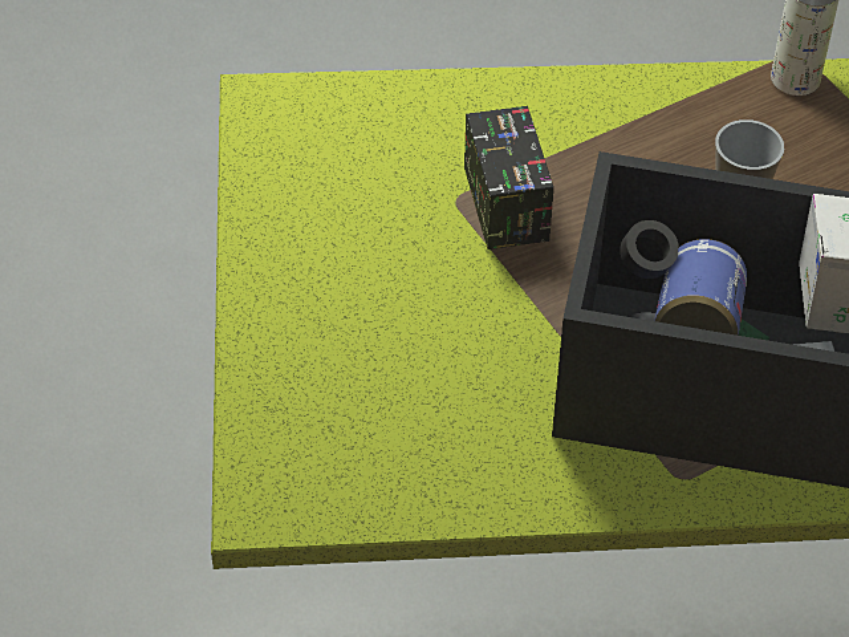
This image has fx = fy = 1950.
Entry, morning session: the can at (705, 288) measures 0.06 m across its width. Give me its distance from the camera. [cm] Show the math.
Actual size ≈ 6.0 cm (your figure)
Edges: (664, 277), (744, 290)
Apparent size = √((744 − 664)² + (290 − 277)²) = 81 px
Depth = focal length × actual size ÷ apparent size = 1950 × 6.0 ÷ 81 = 144.4 cm
